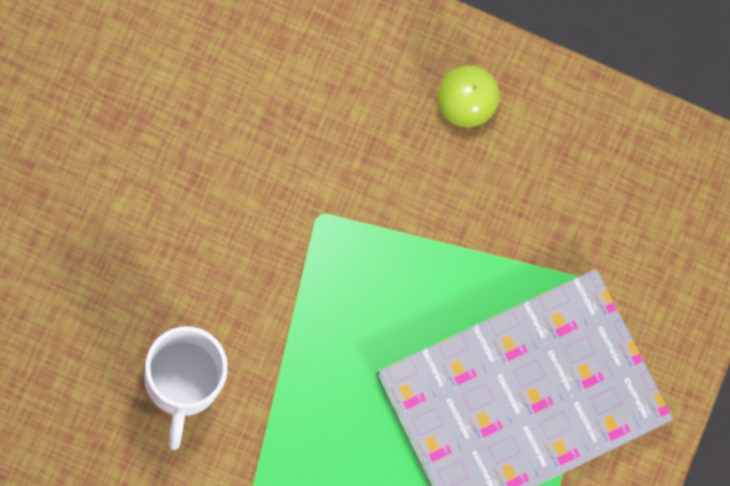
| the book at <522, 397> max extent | 0.24 metres |
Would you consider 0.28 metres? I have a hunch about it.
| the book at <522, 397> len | 0.24 metres |
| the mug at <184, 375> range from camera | 1.54 metres |
